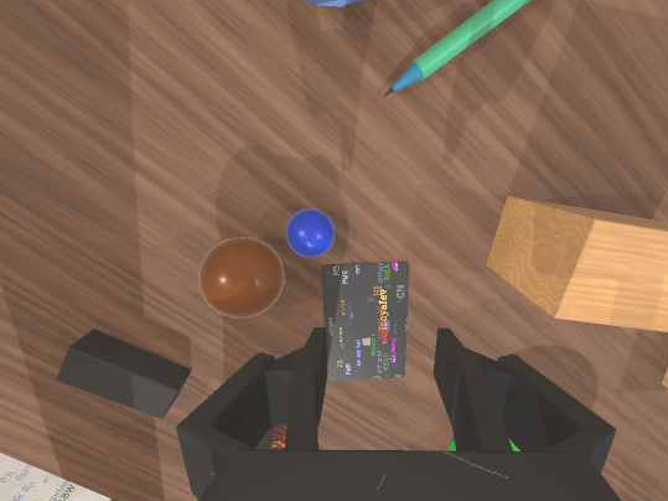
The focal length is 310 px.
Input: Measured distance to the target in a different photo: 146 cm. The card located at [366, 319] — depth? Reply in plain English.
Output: Looks like 19.7 cm.
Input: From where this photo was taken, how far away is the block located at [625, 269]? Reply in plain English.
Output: Looks like 11.4 cm.
